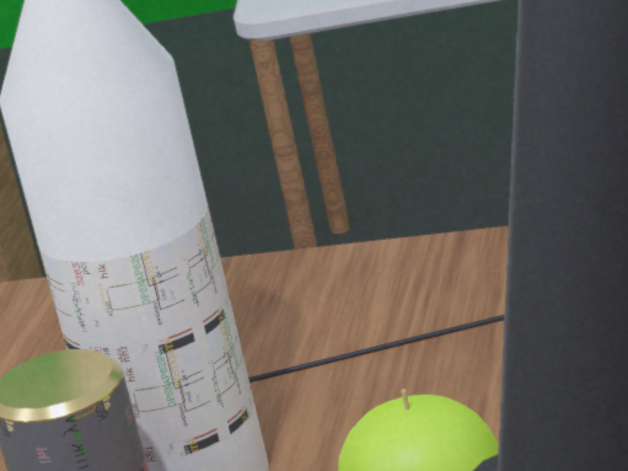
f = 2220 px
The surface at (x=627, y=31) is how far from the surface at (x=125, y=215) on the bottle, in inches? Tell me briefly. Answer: Roughly 18.1 inches in a straight line.
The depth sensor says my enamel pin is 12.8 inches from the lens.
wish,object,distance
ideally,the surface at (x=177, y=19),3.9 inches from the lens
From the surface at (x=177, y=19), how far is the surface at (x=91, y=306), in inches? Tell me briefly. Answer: I'd say 124.8 inches.
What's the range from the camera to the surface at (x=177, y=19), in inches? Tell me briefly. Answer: It's about 166.6 inches away.
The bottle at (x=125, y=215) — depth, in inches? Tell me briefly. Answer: I'd estimate 42.3 inches.
